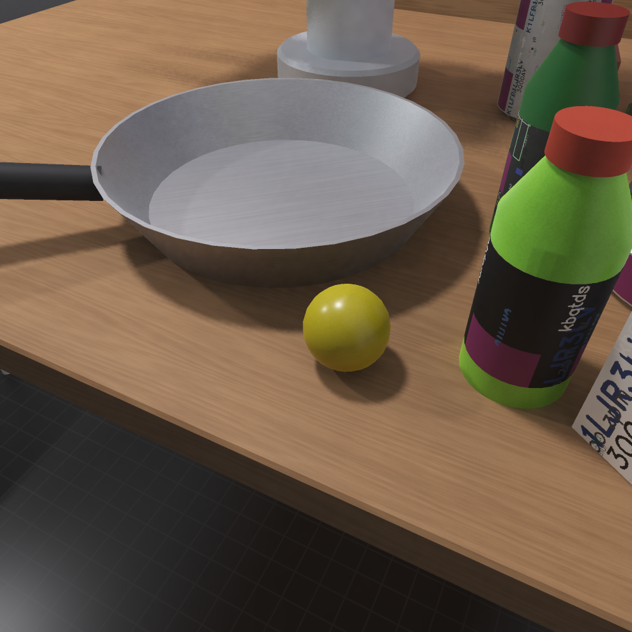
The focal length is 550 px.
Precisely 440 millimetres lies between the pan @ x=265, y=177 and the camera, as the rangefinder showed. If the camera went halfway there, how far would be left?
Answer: 220 millimetres.
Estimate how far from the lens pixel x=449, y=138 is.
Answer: 400 millimetres.
